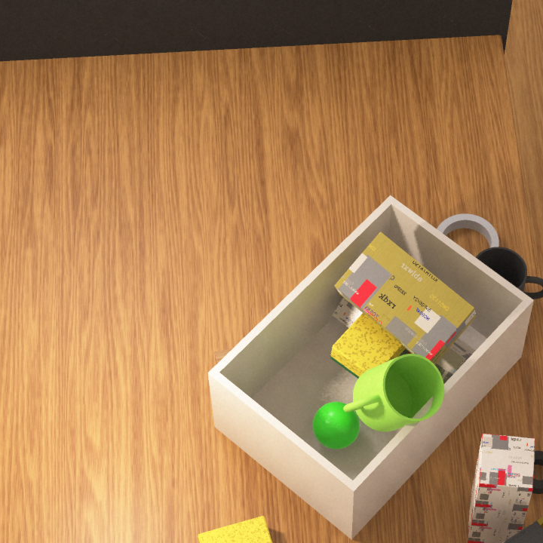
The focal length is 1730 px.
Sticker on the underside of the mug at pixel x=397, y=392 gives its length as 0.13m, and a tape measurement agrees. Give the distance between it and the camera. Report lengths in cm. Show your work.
Actual size = 13.0 cm (as stated)
Edge pixels: (356, 411), (440, 375)
Apparent size = √((440 - 356)² + (411 - 375)²) = 91 px
Distance from the camera = focal length · actual size / apparent size = 1730 · 13.0 / 91 = 247.1 cm
